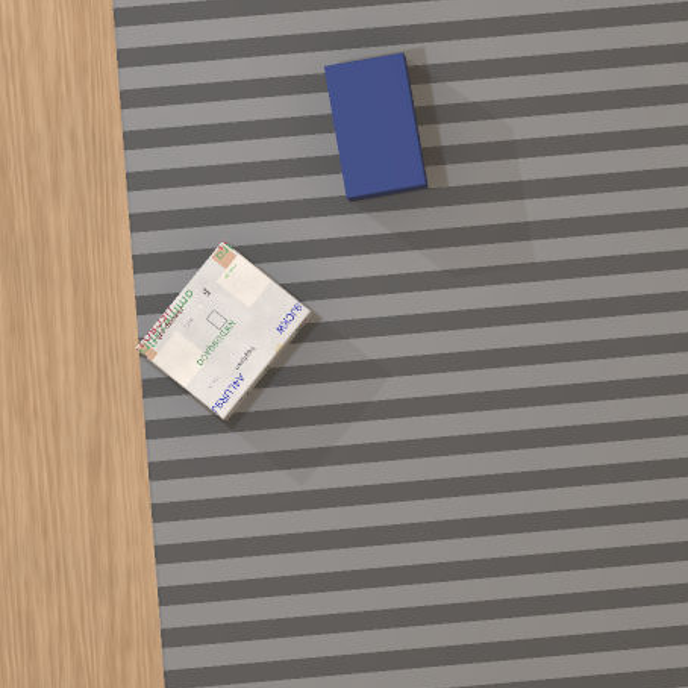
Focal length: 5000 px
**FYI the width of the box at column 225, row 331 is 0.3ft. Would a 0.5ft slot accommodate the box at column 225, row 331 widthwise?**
yes

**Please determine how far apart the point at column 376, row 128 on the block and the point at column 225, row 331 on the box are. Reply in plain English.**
Measured point to point, the point at column 376, row 128 on the block and the point at column 225, row 331 on the box are 0.7ft apart.

